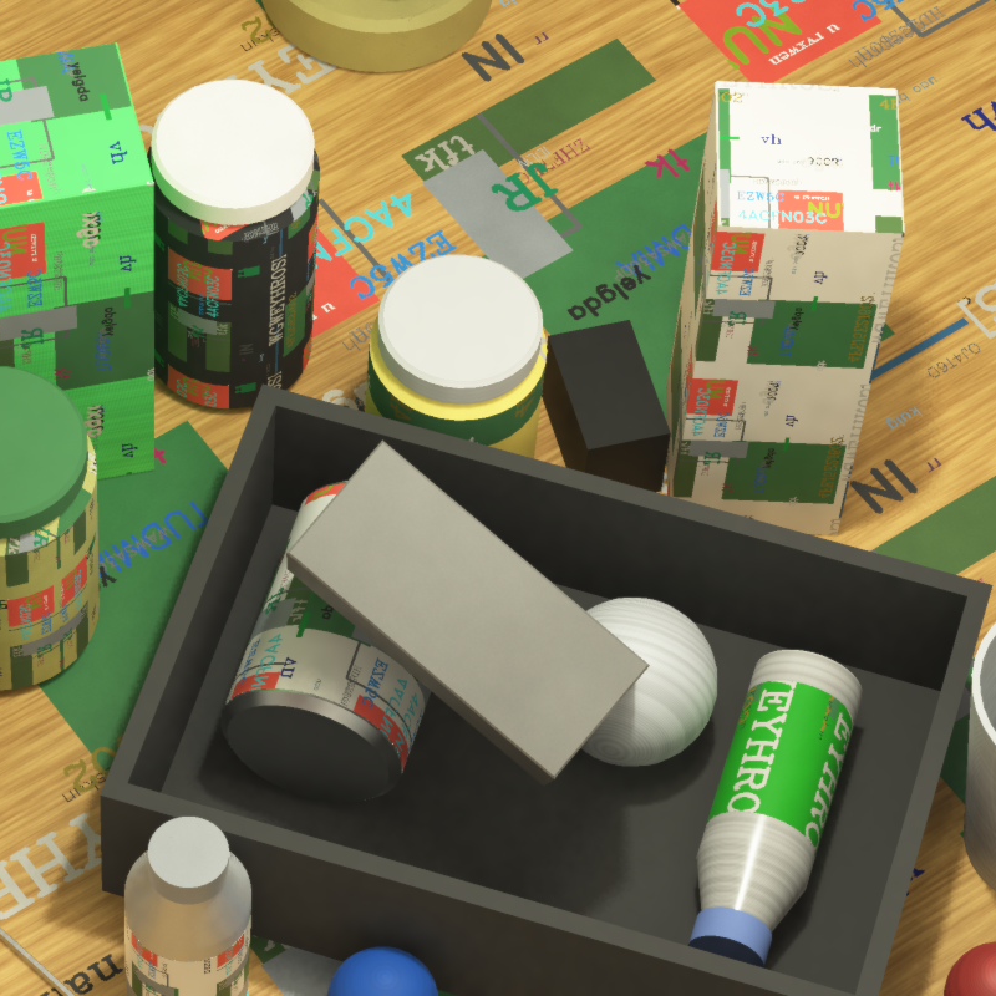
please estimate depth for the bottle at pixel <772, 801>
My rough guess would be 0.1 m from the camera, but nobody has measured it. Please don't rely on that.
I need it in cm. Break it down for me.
Real size: about 4.3 cm
Edge pixels: (718, 789), (825, 821)
Size in the image = sqrt((825 - 718)^2 + (821 - 789)^2) = 112 px
Focal length: about 4630 px
Distance = focal length * real size / size in the image = 4630 * 4.3 / 112 = 177.8 cm
